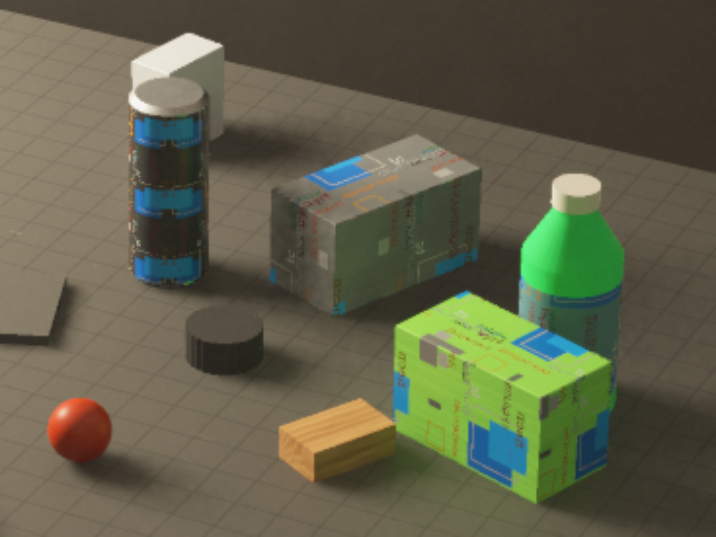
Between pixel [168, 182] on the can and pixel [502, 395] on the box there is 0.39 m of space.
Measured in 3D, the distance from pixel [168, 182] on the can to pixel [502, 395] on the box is 0.39 m.
